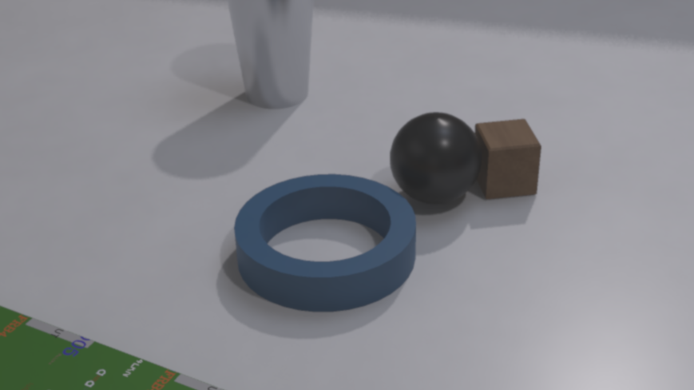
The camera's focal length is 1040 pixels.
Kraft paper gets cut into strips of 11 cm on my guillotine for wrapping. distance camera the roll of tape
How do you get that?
Real size ≈ 10.1 cm
Opposite edges: (235, 243), (415, 243)
Size in the image = 415 - 235 = 180 px
Depth = focal length * real size / size in the image = 1040 * 10.1 / 180 = 58.4 cm
